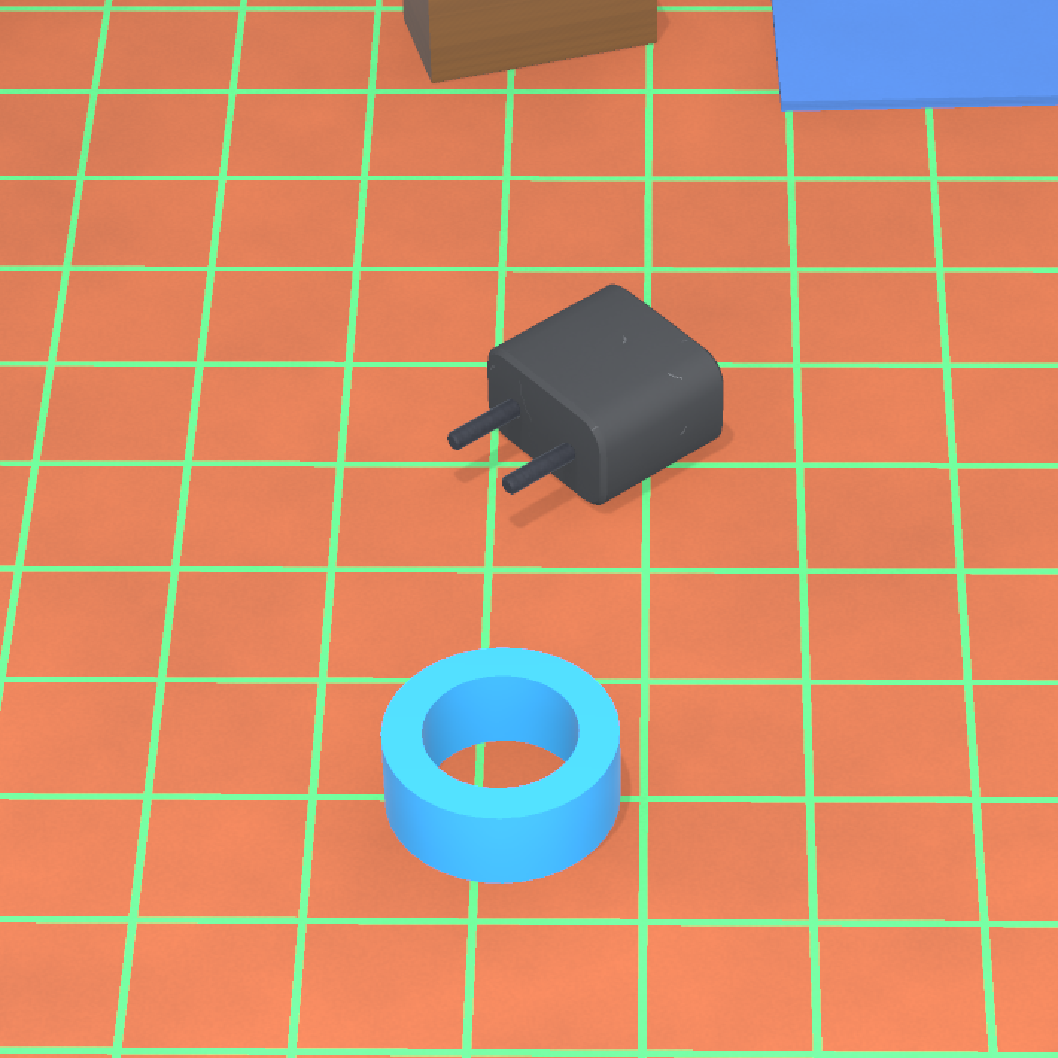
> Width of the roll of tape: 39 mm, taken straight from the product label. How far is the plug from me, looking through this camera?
Approximately 792 mm
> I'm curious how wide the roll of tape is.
39 mm
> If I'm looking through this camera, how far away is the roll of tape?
Approximately 724 mm
